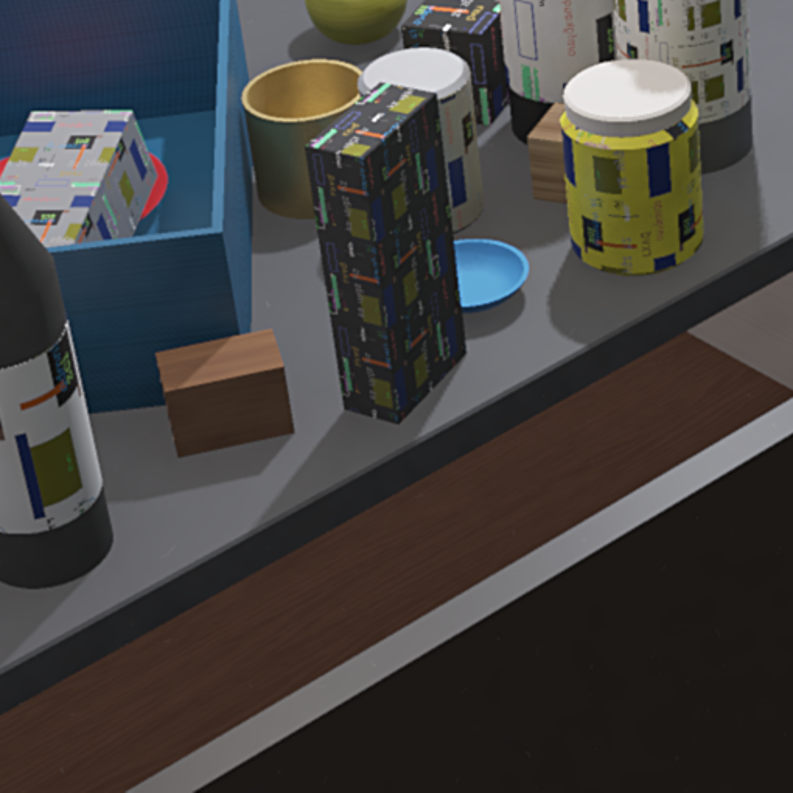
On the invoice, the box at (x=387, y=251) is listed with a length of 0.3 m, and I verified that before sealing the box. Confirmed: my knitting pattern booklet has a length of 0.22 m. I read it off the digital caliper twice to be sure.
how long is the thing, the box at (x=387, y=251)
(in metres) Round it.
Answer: 0.3 m
